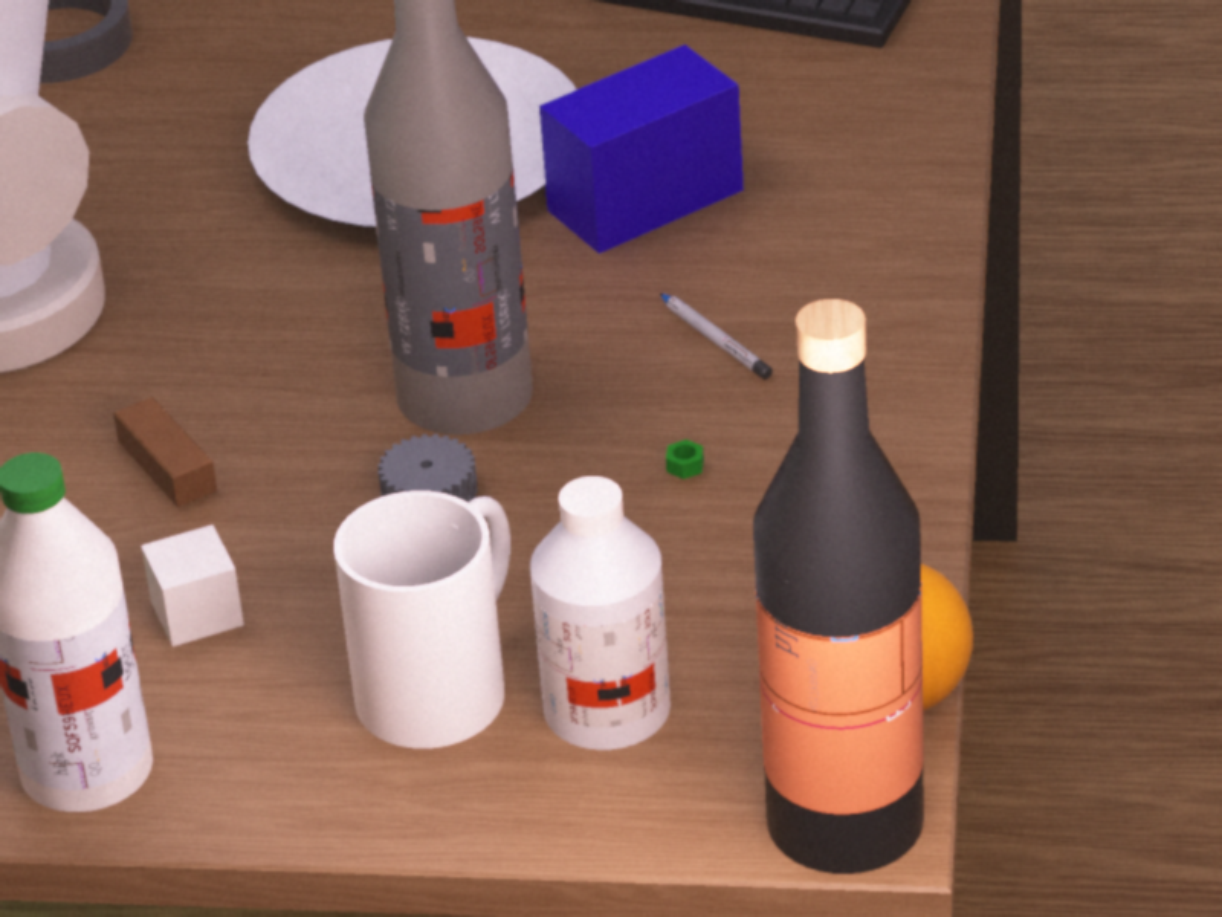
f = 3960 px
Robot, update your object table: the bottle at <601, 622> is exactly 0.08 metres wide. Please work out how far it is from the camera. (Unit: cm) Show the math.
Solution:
Real size = 8.0 cm (your figure)
Endpoints: (535, 617), (663, 608)
Size in the image = sqrt((663 - 535)^2 + (617 - 608)^2) = 128 px
Distance = focal length * real size / size in the image = 3960 * 8.0 / 128 = 247.5 cm
